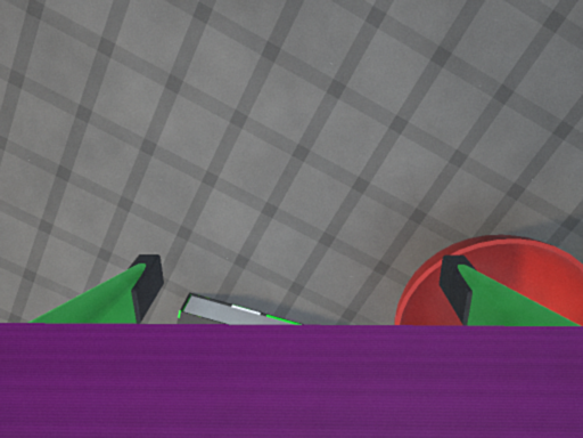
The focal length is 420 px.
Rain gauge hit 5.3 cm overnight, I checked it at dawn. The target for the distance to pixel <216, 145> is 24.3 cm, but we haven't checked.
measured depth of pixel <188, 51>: 26.8 cm.
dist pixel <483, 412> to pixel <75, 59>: 30.1 cm.
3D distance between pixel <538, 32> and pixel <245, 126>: 18.9 cm.
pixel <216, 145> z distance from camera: 28.9 cm.
